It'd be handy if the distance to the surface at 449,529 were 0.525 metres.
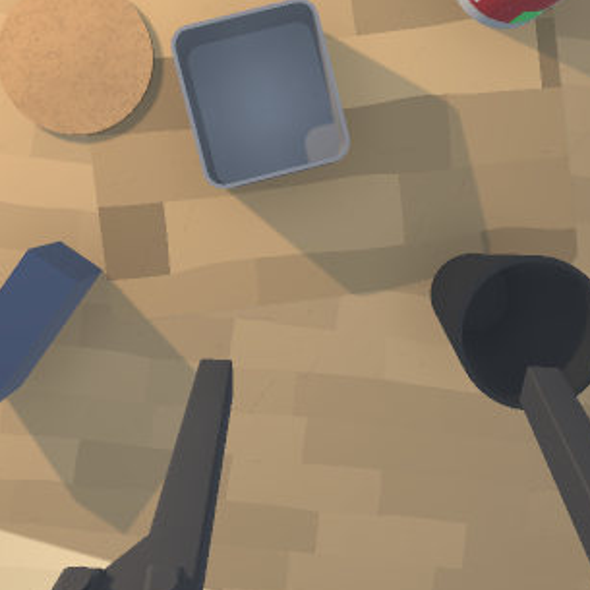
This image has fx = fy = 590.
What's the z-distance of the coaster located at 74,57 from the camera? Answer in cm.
35.6cm
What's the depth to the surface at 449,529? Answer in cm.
42.2cm
